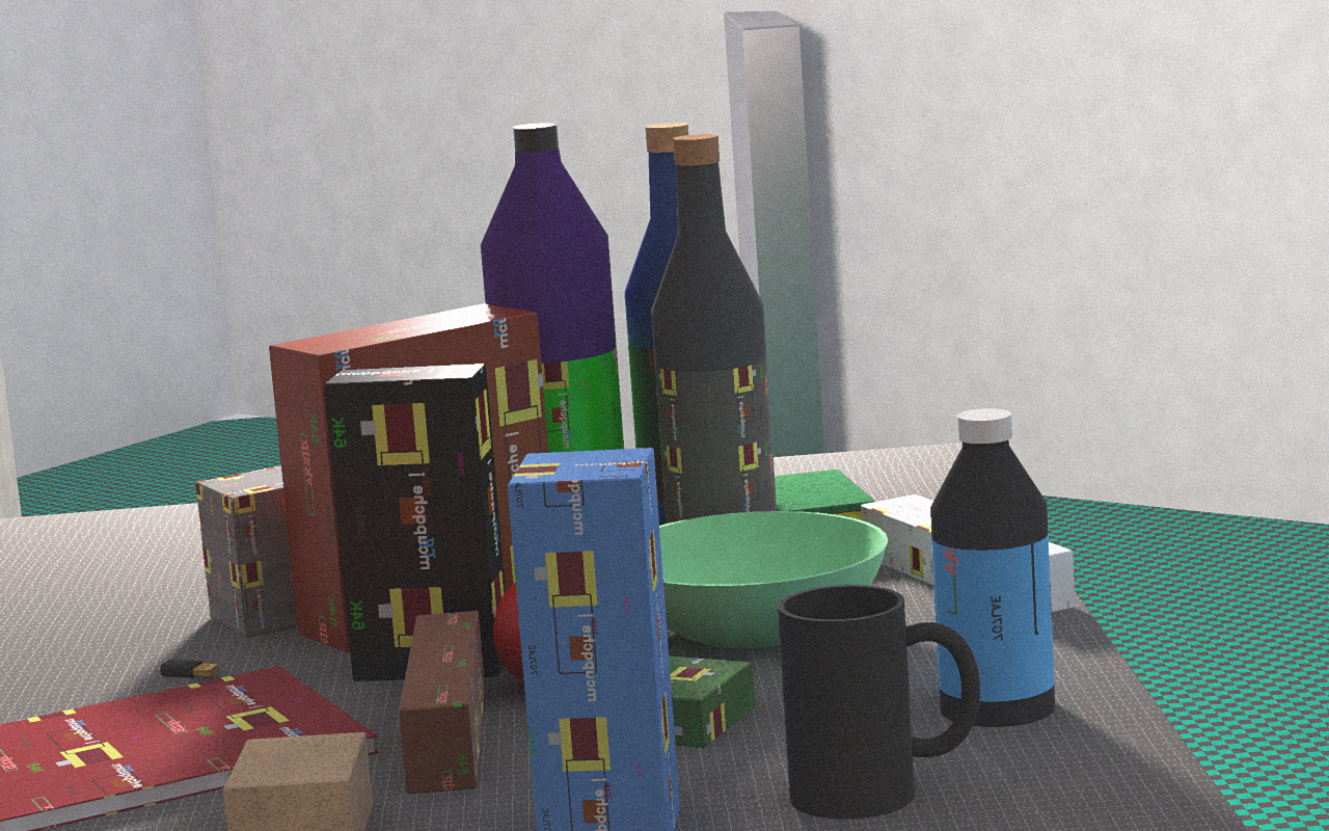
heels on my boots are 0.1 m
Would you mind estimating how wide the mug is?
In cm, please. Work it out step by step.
Distance ≈ 137.3 cm
Edges: (784, 706), (979, 693)
Size in pixels = √((979 - 784)² + (706 - 693)²) = 195 px
Focal length ≈ 2670 px
Real size = distance · size in pixels / focal length = 137.3 · 195 / 2670 = 10.0 cm
